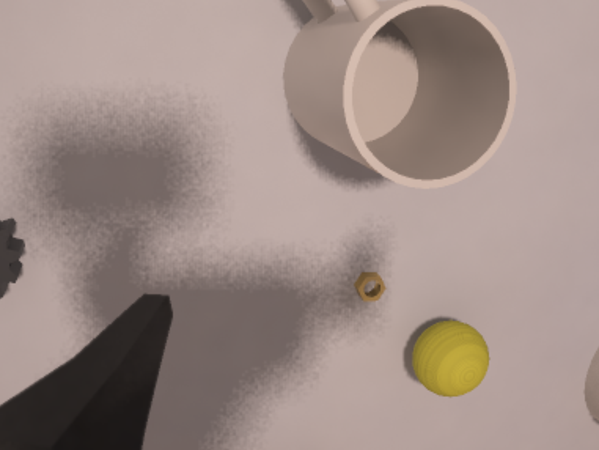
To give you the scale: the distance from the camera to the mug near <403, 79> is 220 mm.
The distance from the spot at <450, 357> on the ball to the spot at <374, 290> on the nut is 38 mm.
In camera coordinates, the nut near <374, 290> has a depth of 242 mm.
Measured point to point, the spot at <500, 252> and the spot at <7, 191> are 189 mm apart.
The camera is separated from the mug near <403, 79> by 220 mm.
